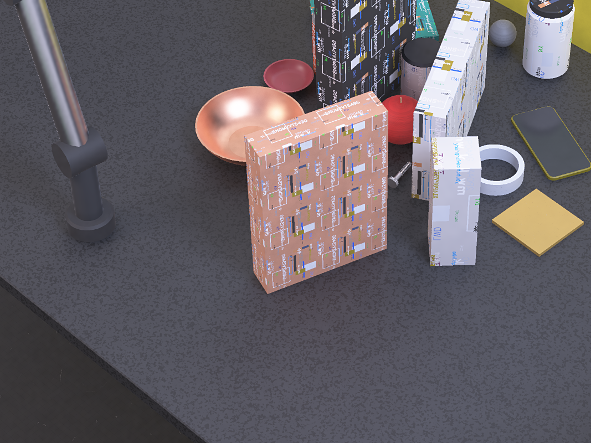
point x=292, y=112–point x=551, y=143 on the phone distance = 1.4ft
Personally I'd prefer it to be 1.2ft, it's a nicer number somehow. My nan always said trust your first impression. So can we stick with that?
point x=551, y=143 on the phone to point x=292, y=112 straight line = 1.4ft
